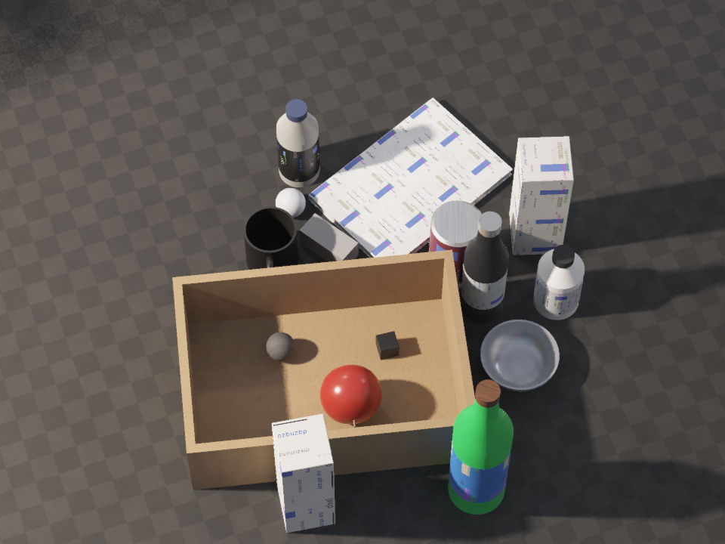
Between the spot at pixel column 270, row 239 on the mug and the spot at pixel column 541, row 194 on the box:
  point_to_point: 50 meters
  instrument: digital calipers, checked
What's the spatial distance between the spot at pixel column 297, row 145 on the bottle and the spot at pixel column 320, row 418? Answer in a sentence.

My estimate is 0.47 meters.

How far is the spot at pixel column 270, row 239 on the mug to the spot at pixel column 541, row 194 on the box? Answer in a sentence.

That 50 meters doesn't fit this picture. I'd estimate 0.41 meters.

